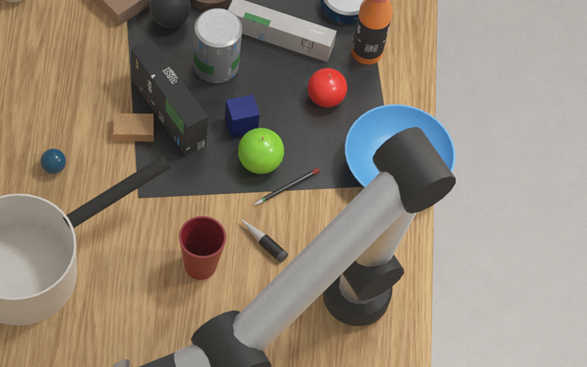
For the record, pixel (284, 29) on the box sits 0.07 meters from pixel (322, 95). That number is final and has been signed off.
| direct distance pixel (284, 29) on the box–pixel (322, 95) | 0.07 meters |
